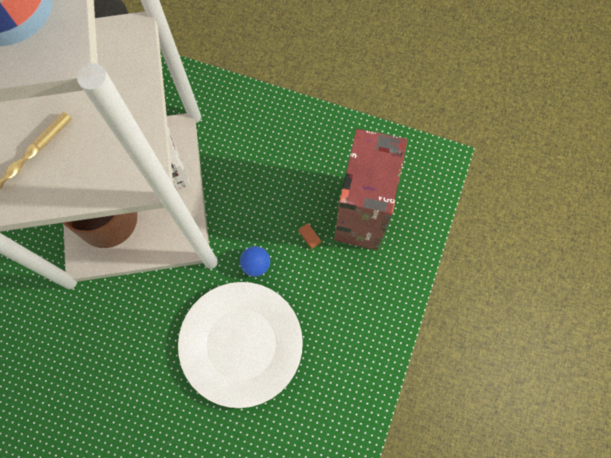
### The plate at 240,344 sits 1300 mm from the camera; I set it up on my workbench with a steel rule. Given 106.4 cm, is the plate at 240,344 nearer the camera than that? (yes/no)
no

